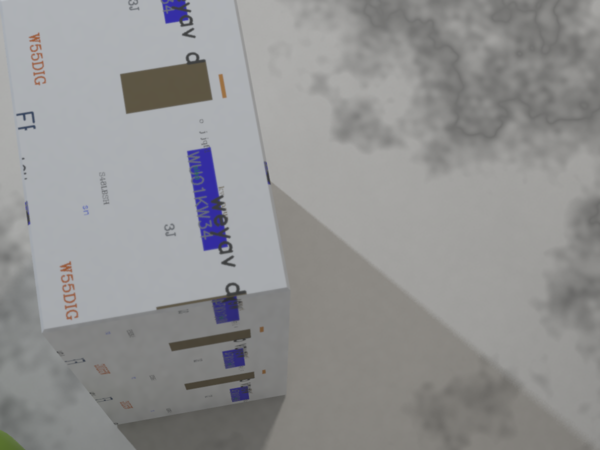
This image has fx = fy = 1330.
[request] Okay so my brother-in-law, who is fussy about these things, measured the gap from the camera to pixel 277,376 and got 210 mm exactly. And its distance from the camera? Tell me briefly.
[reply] 210 mm.
